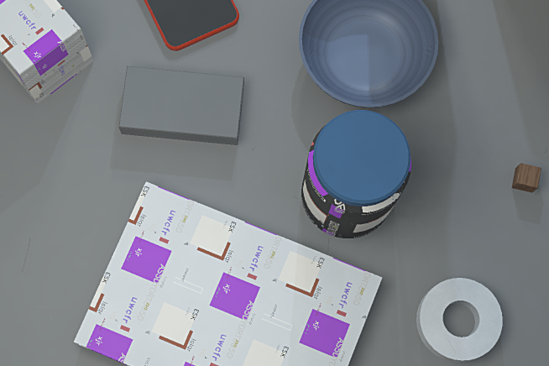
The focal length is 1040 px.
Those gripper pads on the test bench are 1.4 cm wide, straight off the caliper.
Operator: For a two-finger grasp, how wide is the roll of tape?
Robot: 7.4 cm
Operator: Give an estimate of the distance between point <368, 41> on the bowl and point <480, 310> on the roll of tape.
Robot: 27 cm
